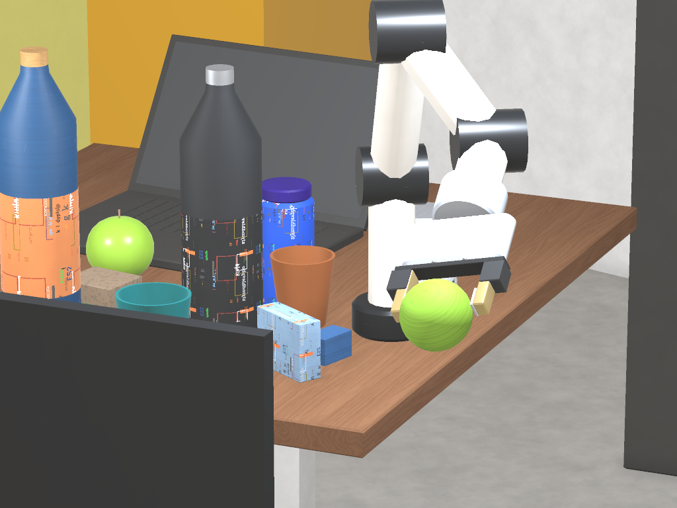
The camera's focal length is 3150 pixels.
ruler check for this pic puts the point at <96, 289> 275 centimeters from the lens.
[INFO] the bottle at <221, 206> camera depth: 261 centimeters
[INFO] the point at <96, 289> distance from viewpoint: 275 centimeters
